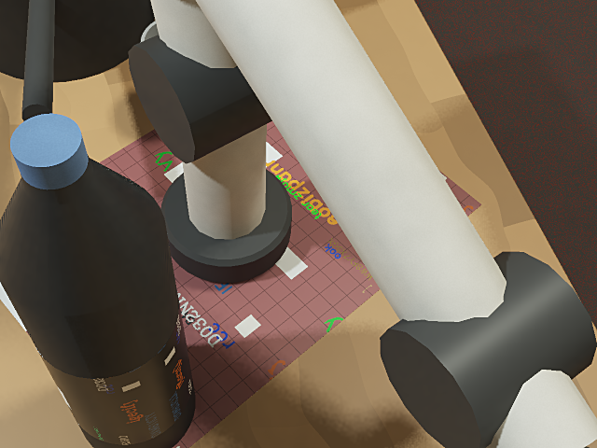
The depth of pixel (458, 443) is 0.441 m.
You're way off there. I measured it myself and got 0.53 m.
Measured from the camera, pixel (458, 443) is 0.53 m away.
